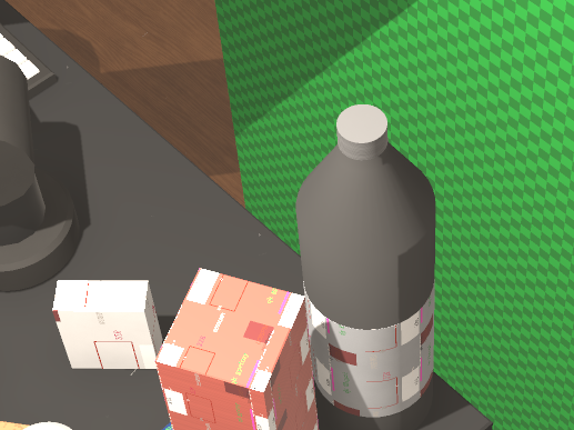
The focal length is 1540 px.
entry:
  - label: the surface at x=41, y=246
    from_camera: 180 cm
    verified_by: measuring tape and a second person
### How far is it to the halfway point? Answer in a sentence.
That comes to 90 cm.

